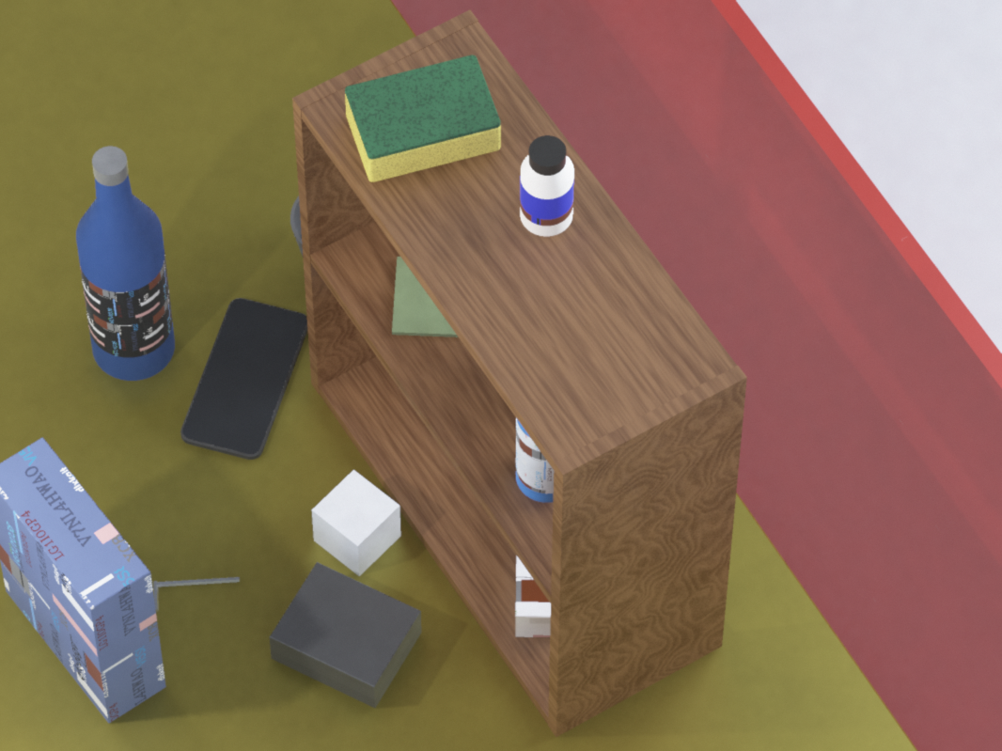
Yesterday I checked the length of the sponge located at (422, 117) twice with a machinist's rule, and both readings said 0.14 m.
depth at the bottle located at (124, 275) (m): 4.71
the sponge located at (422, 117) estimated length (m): 0.14
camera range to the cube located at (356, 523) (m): 4.72
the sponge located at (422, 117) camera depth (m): 4.35
